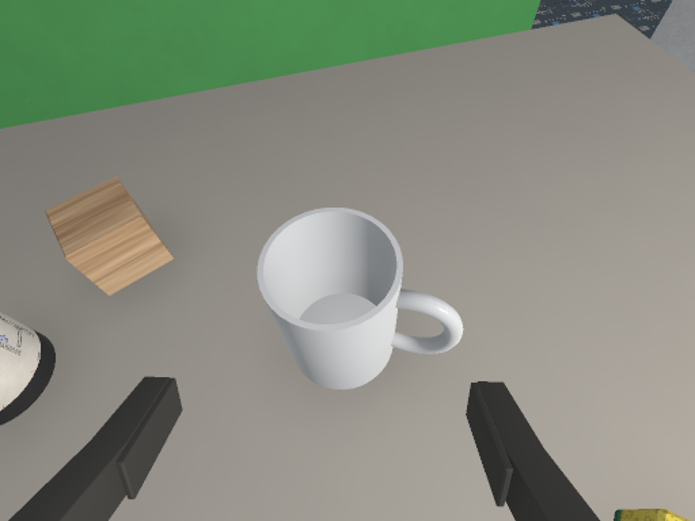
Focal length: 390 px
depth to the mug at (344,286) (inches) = 11
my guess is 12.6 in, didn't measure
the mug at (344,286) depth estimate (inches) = 11
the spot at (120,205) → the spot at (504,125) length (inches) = 13.7
